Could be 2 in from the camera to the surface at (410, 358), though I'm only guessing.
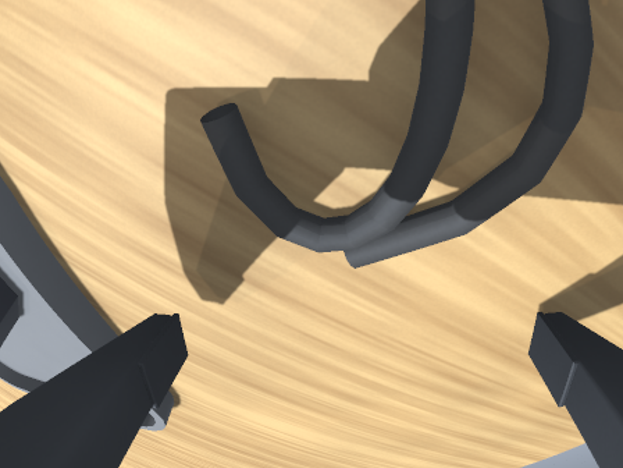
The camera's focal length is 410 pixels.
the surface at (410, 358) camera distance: 4.3 in
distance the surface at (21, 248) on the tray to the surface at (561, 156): 5.2 in
